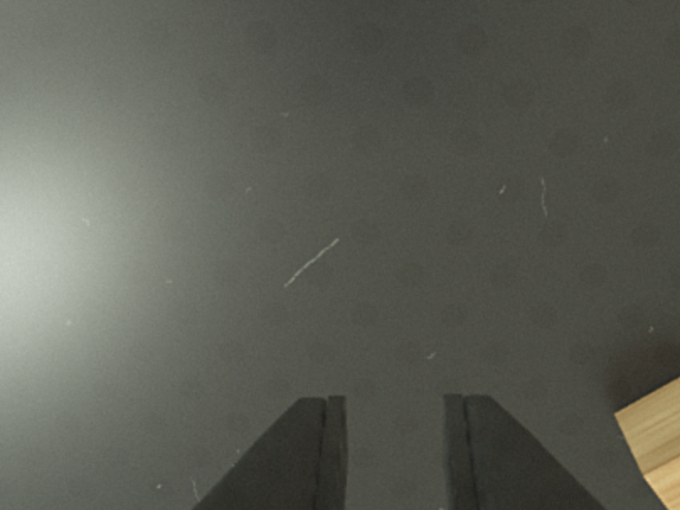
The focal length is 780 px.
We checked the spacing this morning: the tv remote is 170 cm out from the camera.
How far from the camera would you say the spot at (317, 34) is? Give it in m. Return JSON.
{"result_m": 0.218}
